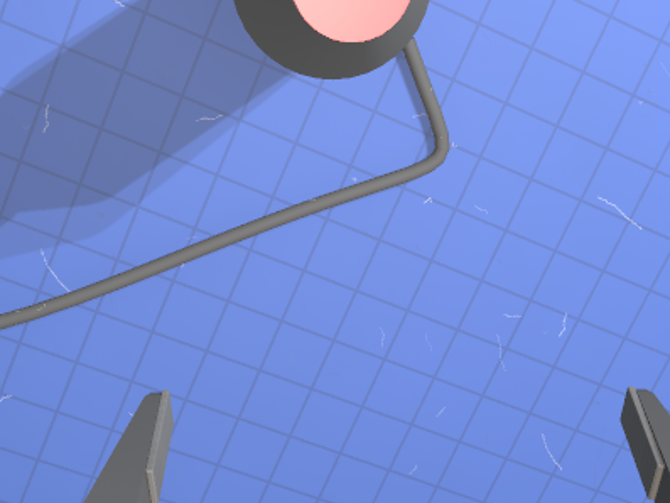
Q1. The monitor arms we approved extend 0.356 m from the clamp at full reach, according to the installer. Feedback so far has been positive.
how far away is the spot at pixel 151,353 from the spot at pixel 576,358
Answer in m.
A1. 0.21 m

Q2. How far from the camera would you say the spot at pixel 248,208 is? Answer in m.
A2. 0.434 m

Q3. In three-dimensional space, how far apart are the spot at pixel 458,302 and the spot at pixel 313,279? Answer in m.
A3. 0.072 m

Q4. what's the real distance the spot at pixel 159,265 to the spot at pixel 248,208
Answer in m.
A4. 0.048 m

